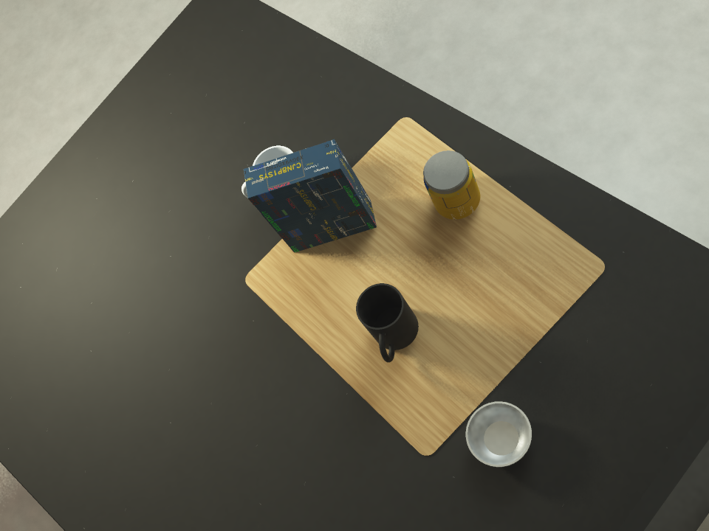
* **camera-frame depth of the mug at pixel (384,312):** 1.6 m
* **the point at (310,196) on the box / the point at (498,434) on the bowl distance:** 0.5 m
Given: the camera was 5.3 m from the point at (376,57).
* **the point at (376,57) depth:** 5.3 m
